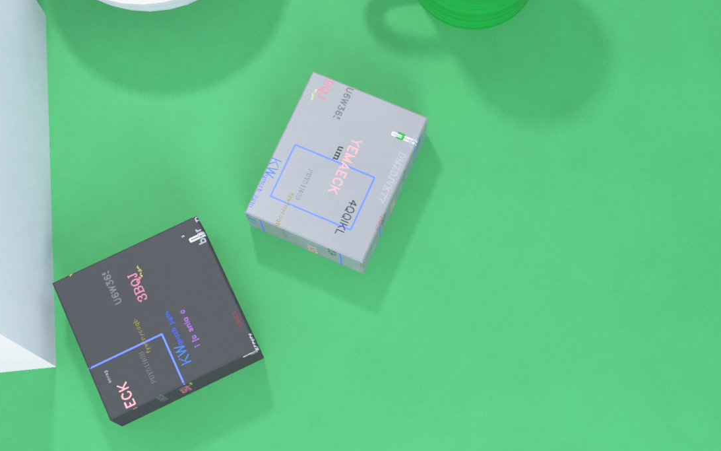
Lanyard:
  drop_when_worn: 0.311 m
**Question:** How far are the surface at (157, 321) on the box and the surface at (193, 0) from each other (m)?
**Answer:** 0.173

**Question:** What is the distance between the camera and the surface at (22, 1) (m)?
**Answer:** 0.635

